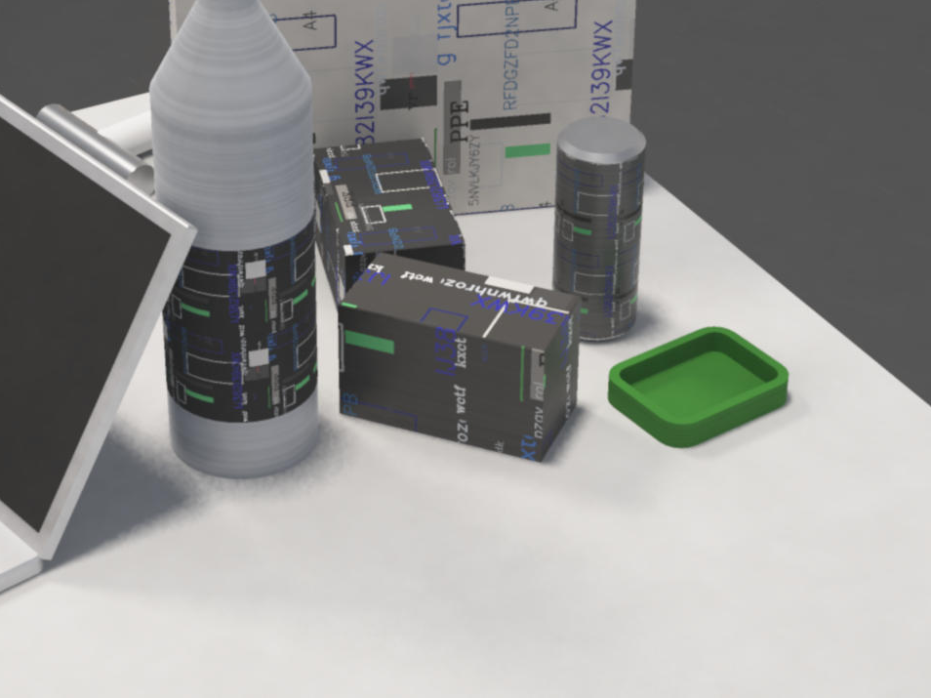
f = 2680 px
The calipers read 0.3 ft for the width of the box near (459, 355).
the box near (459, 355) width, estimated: 0.3 ft
